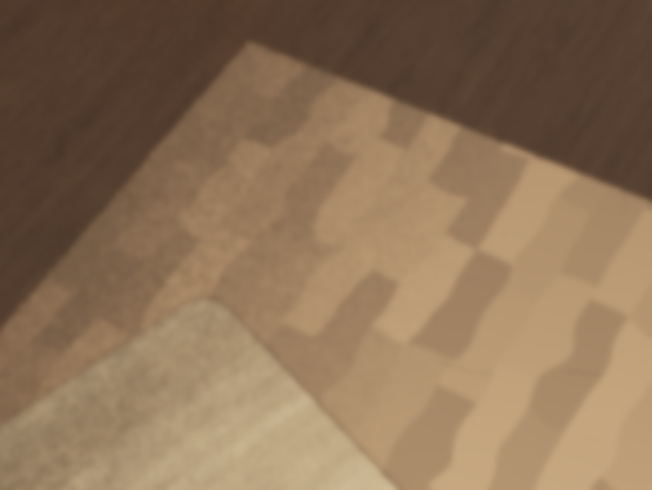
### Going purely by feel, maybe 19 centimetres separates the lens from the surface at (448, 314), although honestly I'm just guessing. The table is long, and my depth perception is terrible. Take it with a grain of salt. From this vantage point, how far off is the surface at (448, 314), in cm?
53.8 centimetres, roughly.

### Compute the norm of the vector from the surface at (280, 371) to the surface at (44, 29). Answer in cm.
Estimated: 151.6 centimetres.

